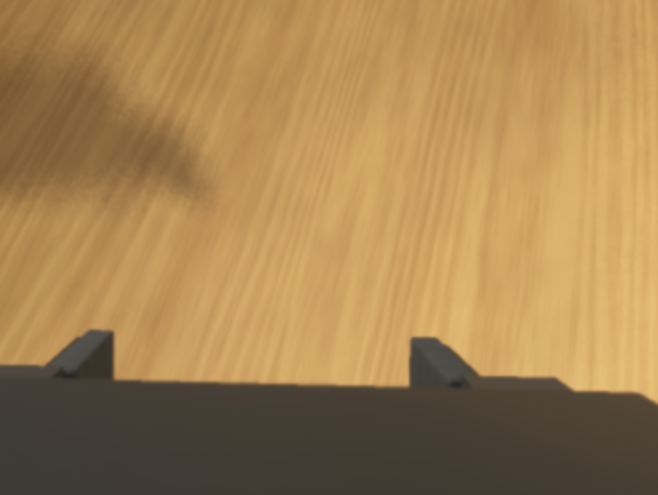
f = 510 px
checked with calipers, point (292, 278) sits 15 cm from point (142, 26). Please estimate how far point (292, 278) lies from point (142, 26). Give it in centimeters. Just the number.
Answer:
15
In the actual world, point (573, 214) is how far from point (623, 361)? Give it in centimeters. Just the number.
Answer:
5.4
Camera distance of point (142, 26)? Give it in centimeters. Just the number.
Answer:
23.5
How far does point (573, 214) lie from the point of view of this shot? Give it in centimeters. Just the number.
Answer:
21.3
